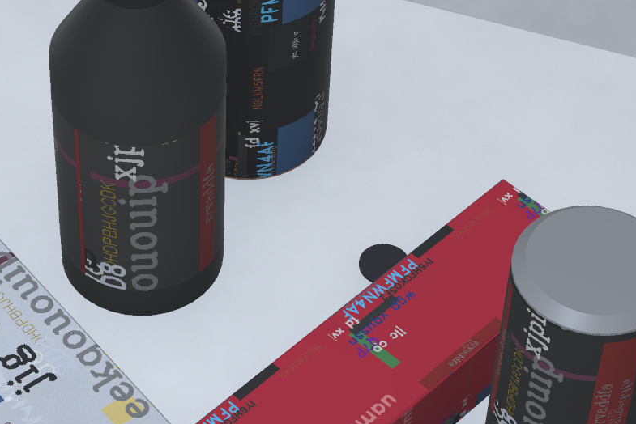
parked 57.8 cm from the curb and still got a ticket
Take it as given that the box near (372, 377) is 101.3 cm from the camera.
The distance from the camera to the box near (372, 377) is 101.3 cm.
